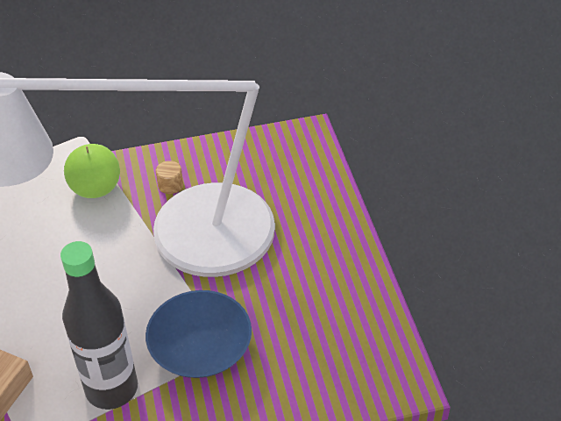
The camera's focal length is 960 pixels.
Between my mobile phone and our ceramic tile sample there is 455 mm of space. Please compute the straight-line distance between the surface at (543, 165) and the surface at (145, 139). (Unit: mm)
1023 mm

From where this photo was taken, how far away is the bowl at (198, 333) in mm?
1125 mm

